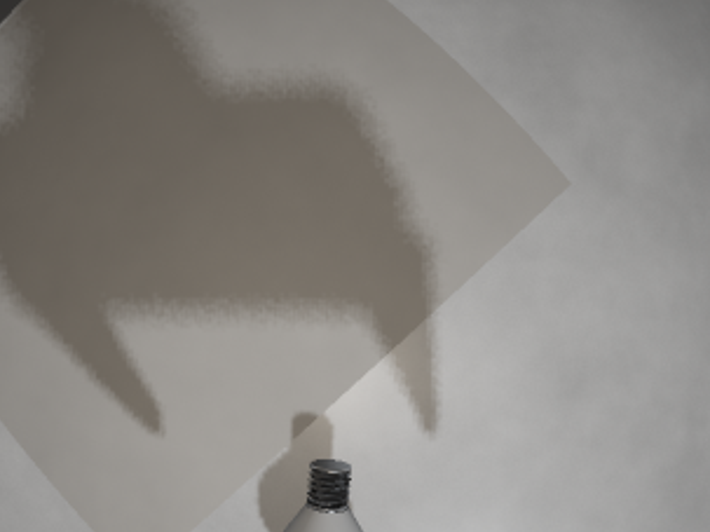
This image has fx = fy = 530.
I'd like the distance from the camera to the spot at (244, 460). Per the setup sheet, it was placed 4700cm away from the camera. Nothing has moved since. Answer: About 20.6cm, going by the photo. Is 4700cm a typo?
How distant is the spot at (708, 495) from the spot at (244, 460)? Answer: Approx. 23.6cm
